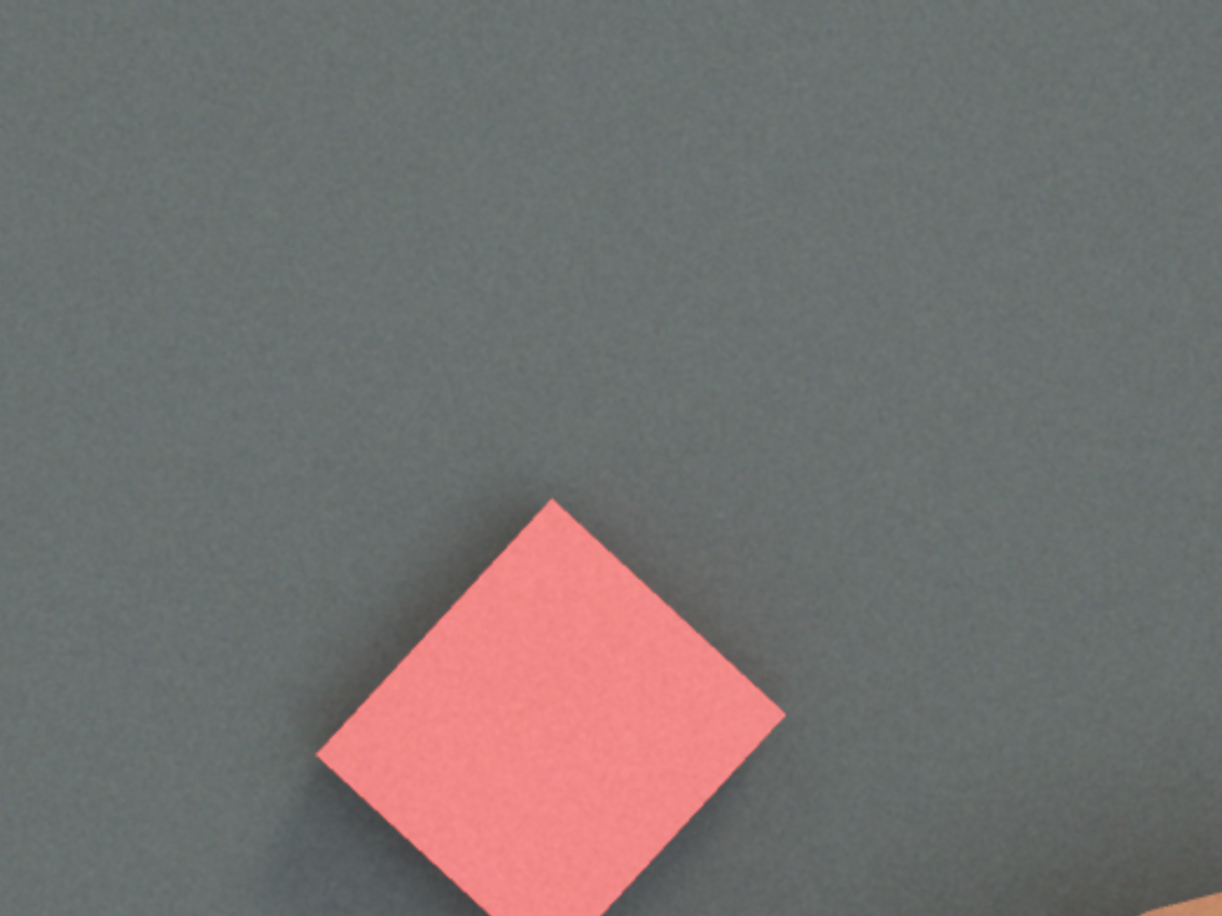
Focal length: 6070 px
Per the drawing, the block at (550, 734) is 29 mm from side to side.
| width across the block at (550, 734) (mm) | 29 |
